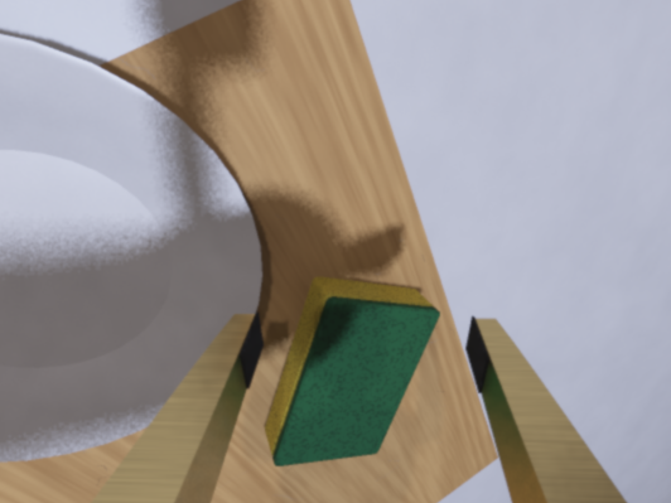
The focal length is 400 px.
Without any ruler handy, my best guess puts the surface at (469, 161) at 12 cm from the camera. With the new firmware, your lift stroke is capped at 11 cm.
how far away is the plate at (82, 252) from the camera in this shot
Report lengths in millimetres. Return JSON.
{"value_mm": 165}

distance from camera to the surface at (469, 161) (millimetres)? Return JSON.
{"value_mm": 219}

